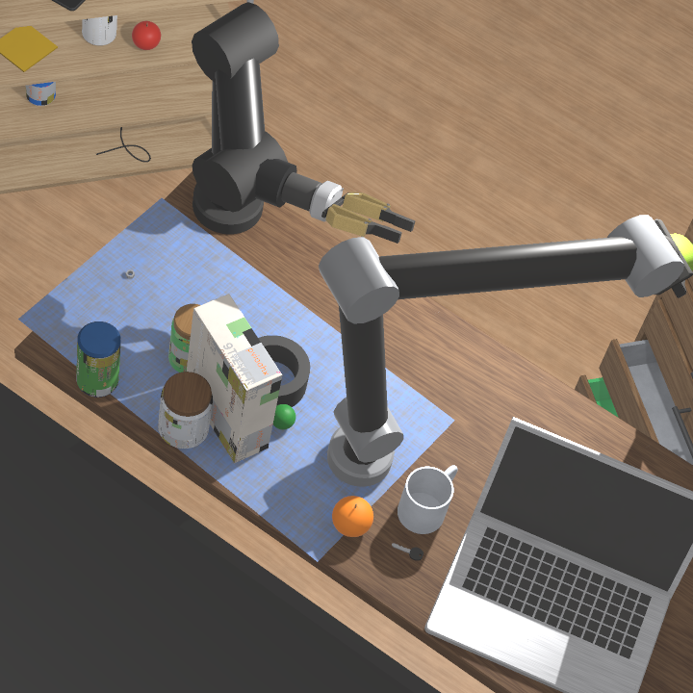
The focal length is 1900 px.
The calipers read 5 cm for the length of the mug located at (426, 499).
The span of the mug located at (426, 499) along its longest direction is 5 cm.
